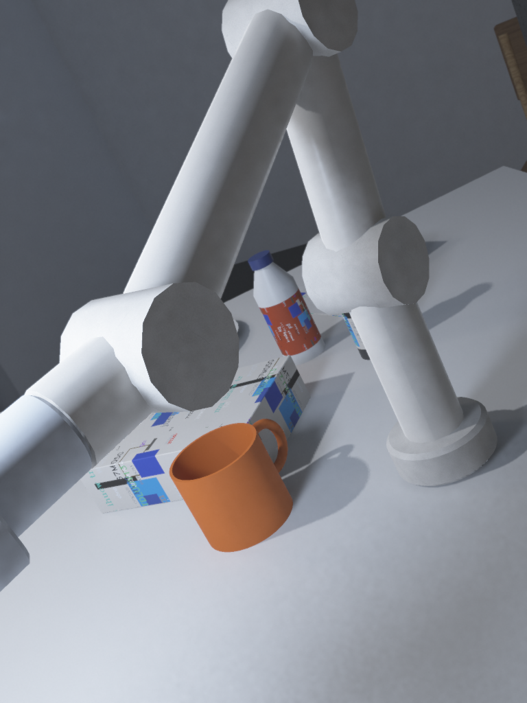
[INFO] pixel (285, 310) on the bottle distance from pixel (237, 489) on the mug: 36.1 cm
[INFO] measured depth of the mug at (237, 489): 74.5 cm
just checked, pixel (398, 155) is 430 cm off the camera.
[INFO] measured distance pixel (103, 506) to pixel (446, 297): 51.7 cm
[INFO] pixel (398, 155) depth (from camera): 430 cm
